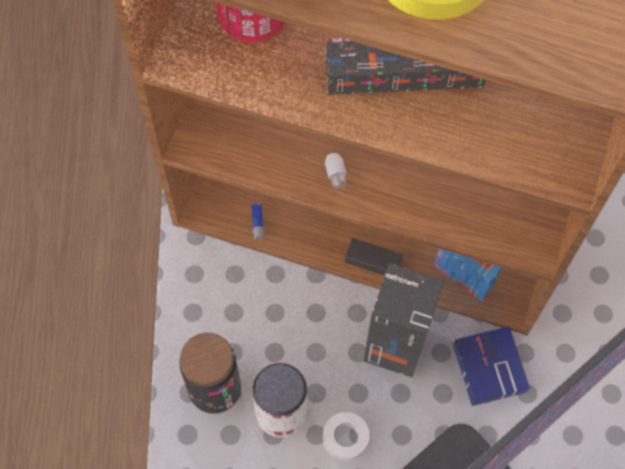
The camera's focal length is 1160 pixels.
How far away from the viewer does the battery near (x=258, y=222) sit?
Relative to the camera, the battery near (x=258, y=222) sits at a depth of 1.58 m.
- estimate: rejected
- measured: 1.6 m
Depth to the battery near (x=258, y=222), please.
The camera is separated from the battery near (x=258, y=222) by 1.6 m.
